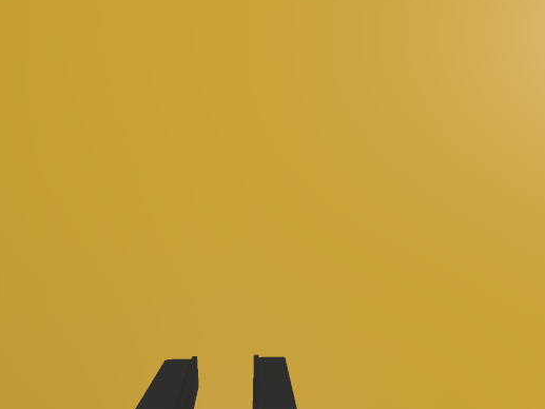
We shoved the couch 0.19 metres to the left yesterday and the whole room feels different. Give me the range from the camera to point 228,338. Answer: 0.217 metres.
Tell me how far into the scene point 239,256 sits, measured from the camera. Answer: 0.204 metres.
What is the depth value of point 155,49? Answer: 0.168 metres.
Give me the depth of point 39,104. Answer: 0.167 metres.
